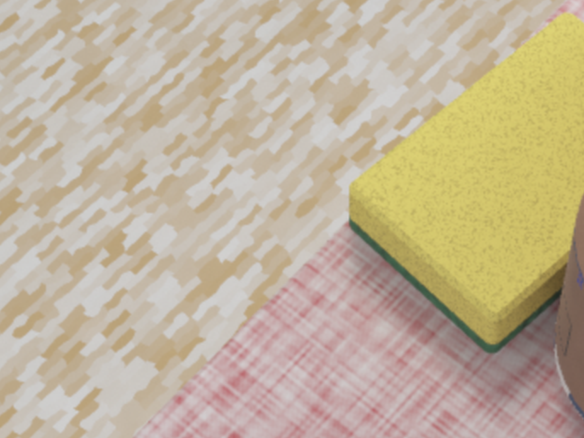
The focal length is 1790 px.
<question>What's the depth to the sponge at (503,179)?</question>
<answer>In camera coordinates, the sponge at (503,179) has a depth of 58.6 cm.</answer>
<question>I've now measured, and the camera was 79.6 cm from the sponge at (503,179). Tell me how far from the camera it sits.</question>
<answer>The camera sees the sponge at (503,179) at a depth of 79.6 cm.</answer>
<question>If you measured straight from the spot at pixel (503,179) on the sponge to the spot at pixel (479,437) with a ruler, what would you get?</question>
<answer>Measured in 3D, the distance from the spot at pixel (503,179) on the sponge to the spot at pixel (479,437) is 11.4 cm.</answer>
